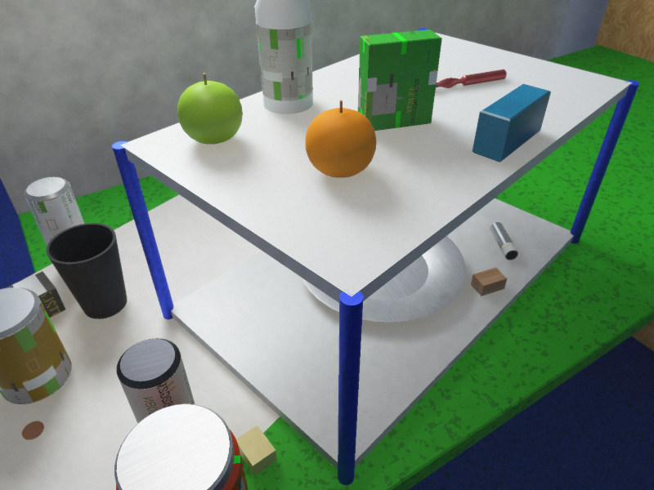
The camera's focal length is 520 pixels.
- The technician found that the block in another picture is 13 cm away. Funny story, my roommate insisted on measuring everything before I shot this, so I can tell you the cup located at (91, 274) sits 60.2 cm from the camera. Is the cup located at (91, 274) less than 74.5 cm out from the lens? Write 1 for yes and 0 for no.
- 1
